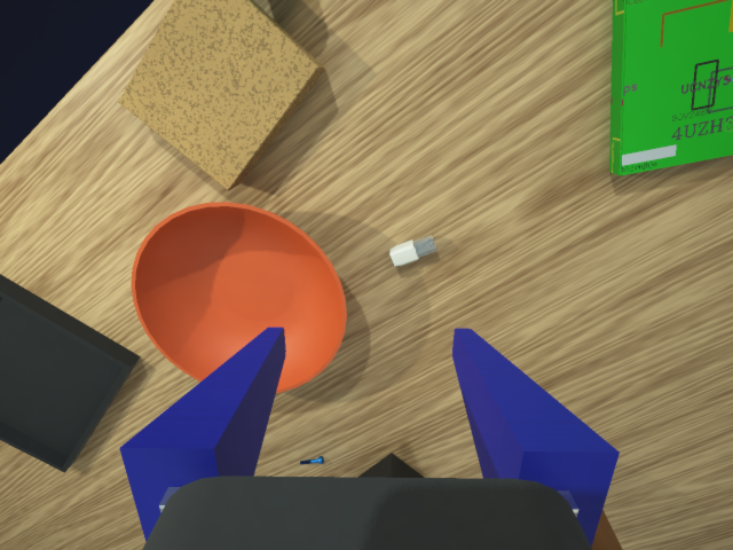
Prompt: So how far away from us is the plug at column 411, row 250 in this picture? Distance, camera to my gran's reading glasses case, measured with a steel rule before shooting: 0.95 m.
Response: 0.315 m.

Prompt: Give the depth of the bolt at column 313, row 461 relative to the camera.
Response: 0.428 m.

